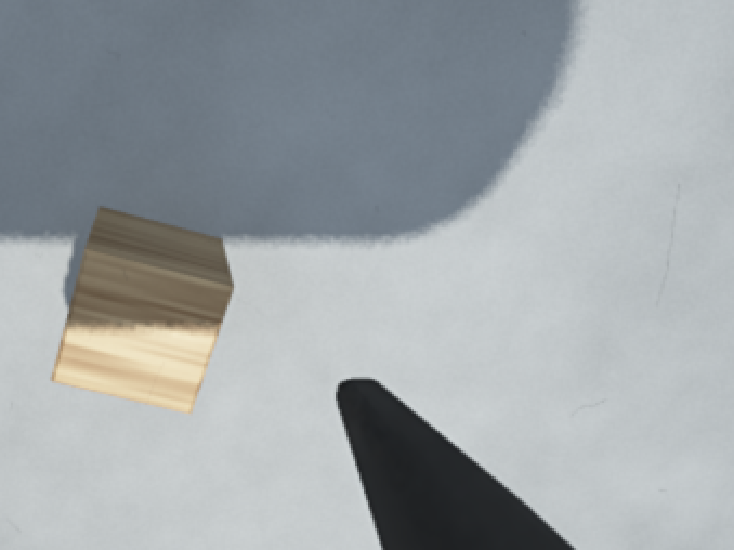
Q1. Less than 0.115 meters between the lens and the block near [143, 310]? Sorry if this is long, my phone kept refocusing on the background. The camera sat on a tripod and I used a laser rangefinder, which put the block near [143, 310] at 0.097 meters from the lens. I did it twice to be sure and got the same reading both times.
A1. yes

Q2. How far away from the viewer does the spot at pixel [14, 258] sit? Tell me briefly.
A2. Depth: 0.11 meters.

